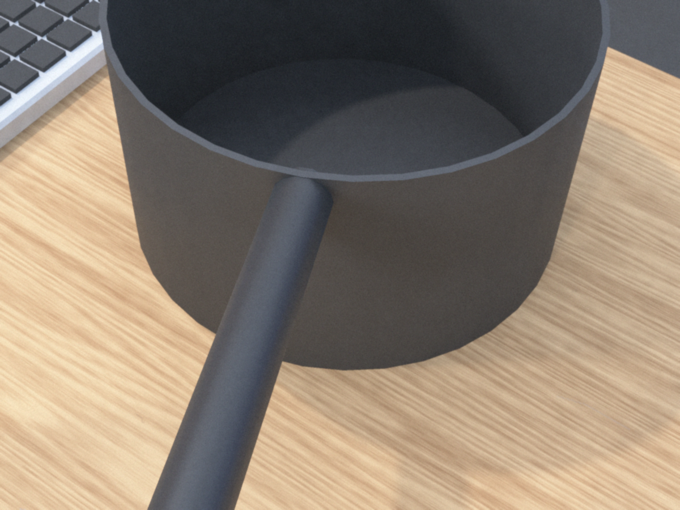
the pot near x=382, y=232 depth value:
18 in
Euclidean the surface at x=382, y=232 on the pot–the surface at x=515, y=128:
7.1 in
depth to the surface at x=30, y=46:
24.8 in
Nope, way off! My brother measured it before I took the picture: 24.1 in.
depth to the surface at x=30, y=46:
24.1 in
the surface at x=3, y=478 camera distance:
18.6 in
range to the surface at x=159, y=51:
21.9 in
